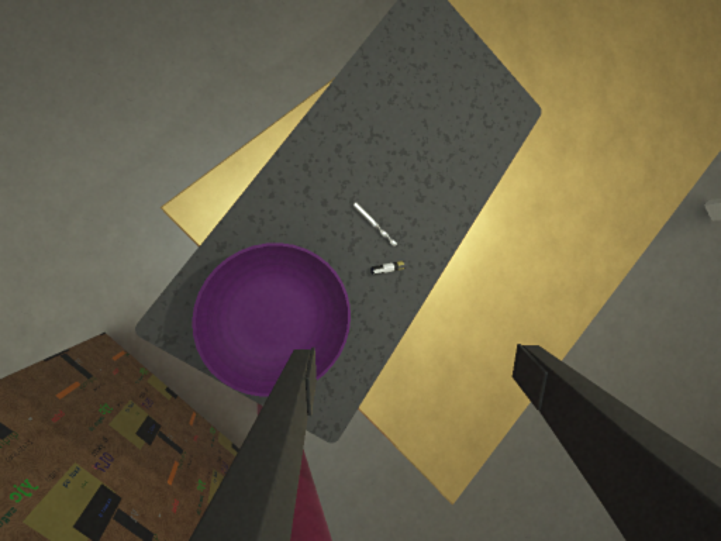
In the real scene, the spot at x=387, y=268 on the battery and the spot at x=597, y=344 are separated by 1.463 meters, point to point.
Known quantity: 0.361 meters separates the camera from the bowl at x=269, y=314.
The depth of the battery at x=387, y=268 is 0.399 meters.
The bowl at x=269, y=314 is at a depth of 0.361 meters.
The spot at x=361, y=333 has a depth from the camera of 0.4 meters.
